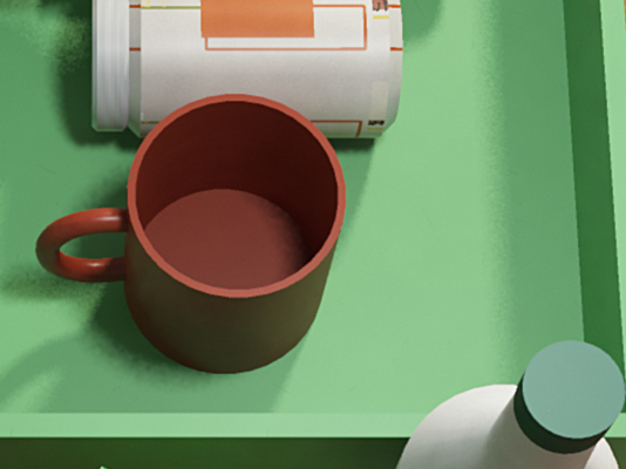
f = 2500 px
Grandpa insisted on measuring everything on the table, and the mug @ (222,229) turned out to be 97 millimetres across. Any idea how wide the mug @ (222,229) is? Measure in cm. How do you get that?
Physical size: about 9.7 cm (given)
Answer: 9.7 cm
